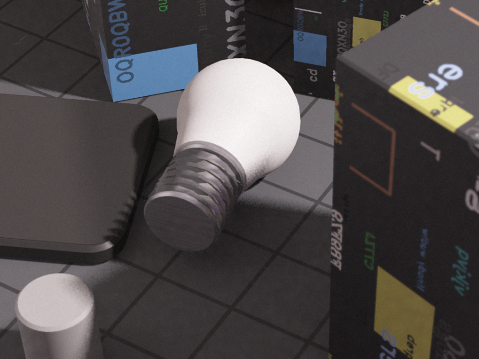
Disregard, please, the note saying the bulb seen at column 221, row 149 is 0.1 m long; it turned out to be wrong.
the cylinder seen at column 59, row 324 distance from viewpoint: 0.36 m.
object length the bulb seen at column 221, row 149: 0.07 m.
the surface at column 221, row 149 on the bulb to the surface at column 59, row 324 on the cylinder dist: 0.08 m.
